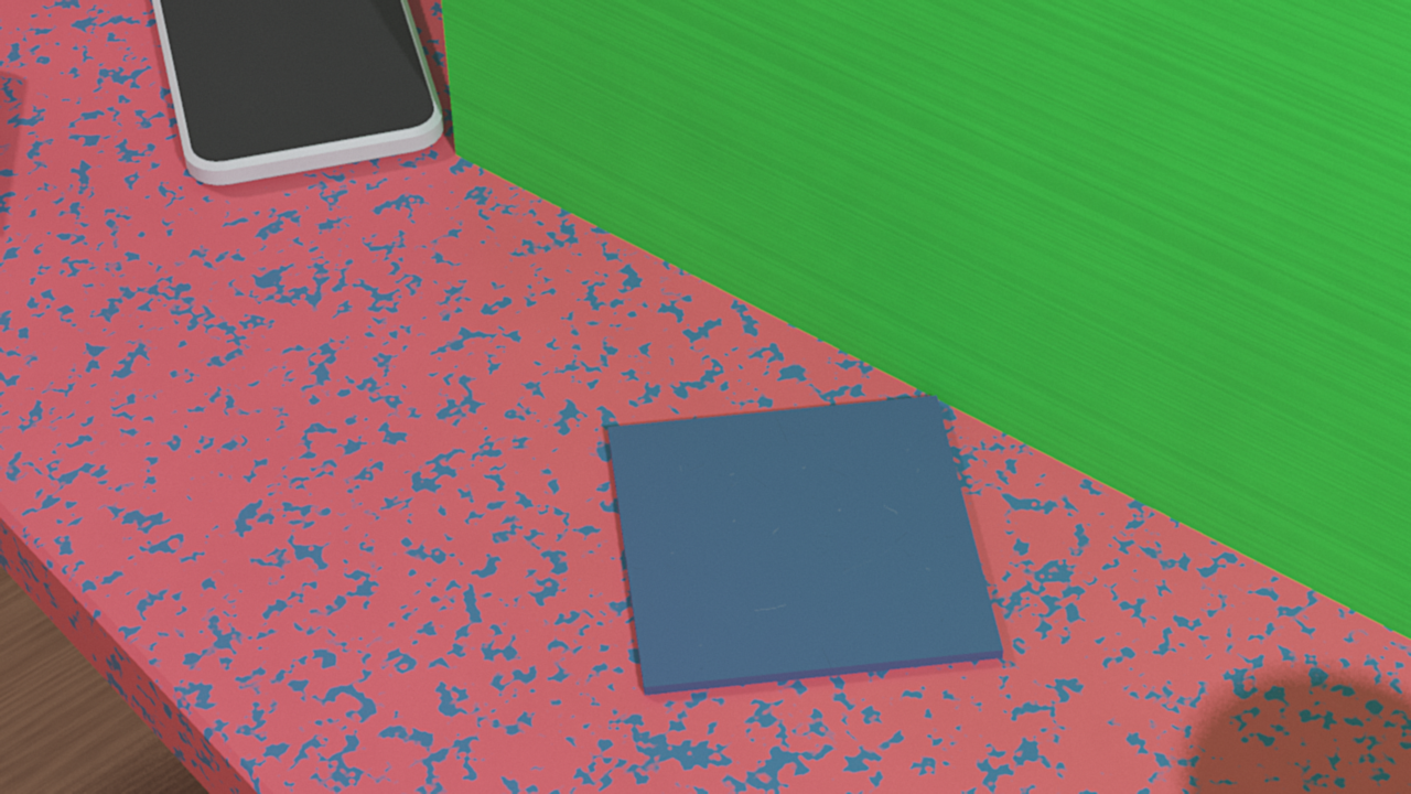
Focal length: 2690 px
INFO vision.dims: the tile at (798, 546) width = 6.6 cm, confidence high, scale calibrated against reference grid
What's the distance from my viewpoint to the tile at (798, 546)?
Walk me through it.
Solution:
True size ≈ 6.6 cm, as given
Edge pixels: (627, 561), (970, 525)
Size in the image = √((970 − 627)² + (561 − 525)²) = 345 px
Distance from the camera = focal length × true size ÷ size in the image = 2690 × 6.6 ÷ 345 = 51.5 cm
